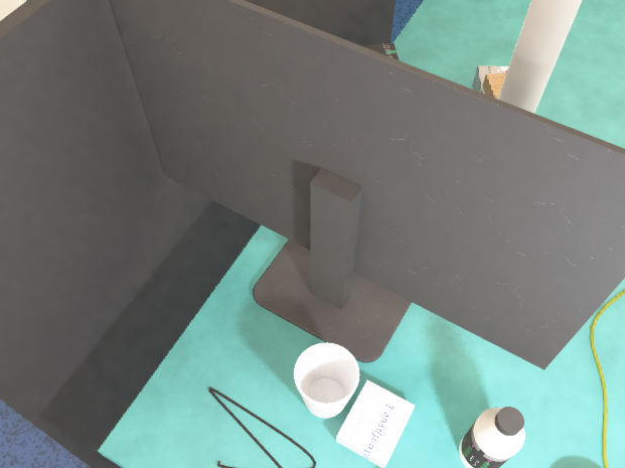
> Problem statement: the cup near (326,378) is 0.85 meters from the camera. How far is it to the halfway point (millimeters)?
425 millimeters
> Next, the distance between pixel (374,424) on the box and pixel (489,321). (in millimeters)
201 millimeters
